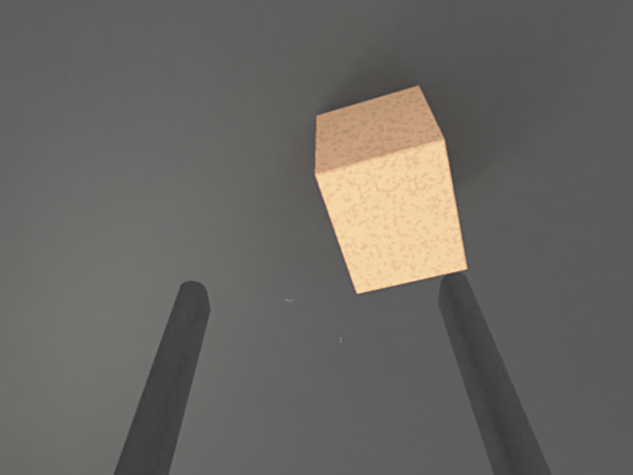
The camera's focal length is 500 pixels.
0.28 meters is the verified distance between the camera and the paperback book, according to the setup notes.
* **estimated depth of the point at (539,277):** 0.31 meters.
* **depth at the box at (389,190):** 0.2 meters.
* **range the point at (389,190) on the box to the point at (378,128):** 0.03 meters.
